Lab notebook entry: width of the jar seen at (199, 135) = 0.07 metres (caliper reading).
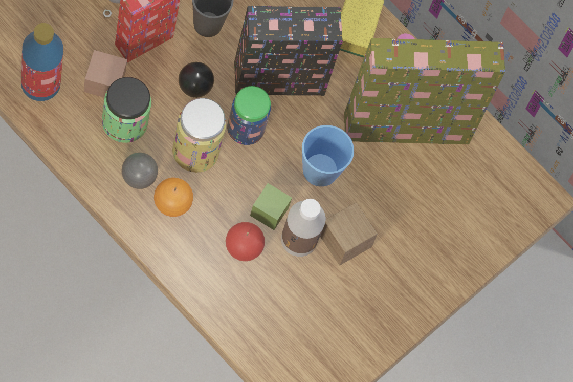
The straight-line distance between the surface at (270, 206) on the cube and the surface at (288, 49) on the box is 0.24 metres.
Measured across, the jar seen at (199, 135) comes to 0.07 metres.
